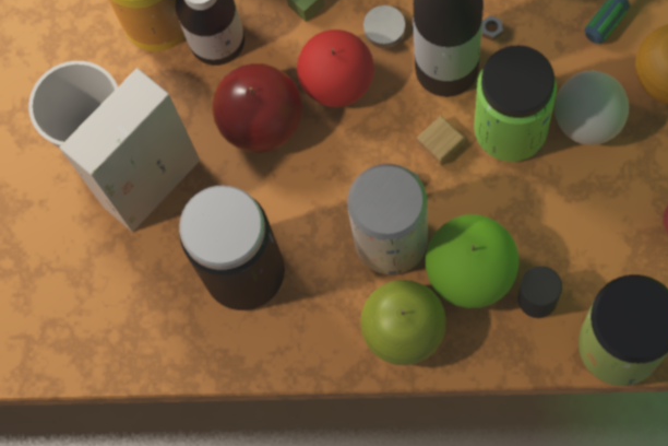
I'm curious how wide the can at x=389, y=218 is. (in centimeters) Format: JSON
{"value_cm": 6.4}
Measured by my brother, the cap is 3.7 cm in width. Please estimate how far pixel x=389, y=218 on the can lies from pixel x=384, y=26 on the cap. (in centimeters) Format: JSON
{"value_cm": 24.1}
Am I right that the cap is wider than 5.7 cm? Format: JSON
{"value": false}
